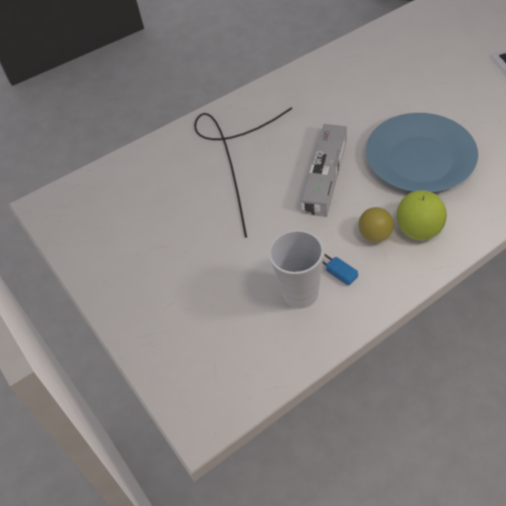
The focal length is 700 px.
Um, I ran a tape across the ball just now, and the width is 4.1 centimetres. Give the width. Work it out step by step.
Physical span = 4.1 cm (given)
Answer: 4.1 cm
